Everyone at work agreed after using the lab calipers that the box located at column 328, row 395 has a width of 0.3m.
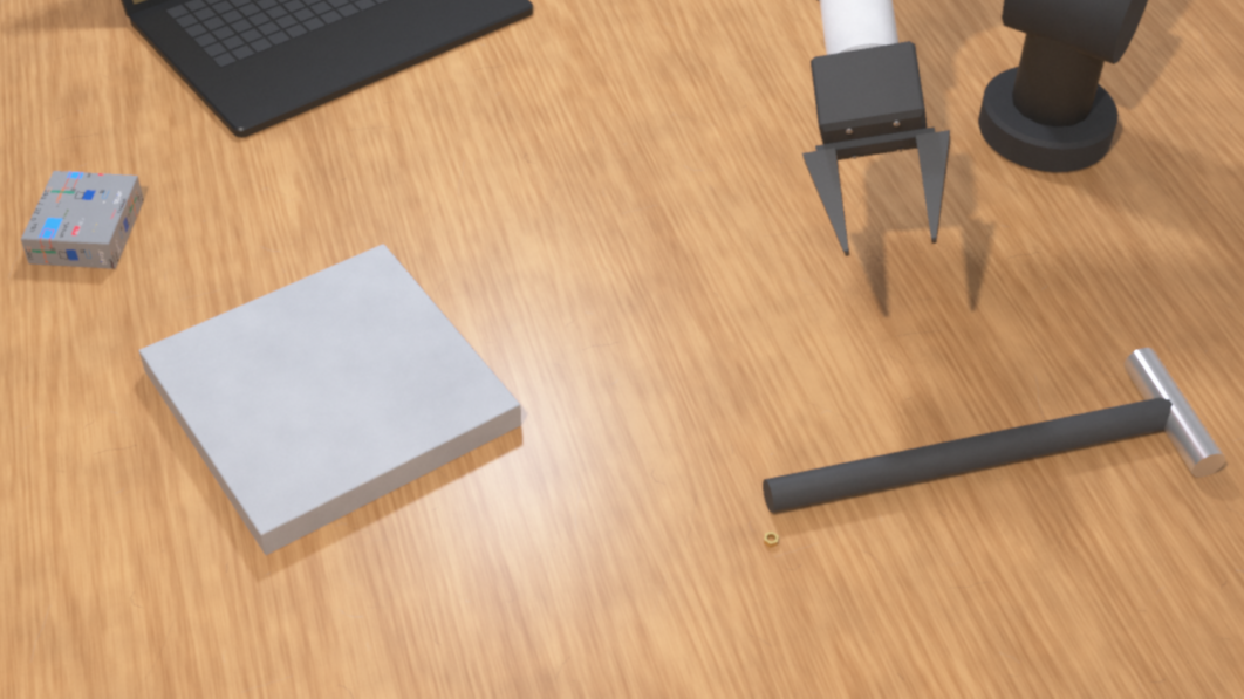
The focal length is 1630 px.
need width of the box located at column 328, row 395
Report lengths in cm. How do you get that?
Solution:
Physical size ~ 30.0 cm, as given
There's nothing to calculate: the width is 30.0 cm.
